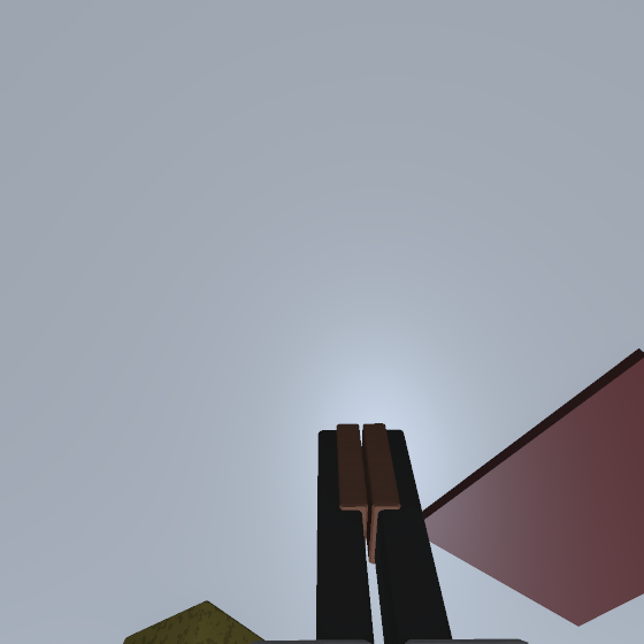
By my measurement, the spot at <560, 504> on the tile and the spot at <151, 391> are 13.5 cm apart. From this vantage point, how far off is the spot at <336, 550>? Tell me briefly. That's 8.1 cm.
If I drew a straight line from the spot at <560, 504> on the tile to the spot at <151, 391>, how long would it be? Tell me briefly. From what you told me, 13.5 cm.
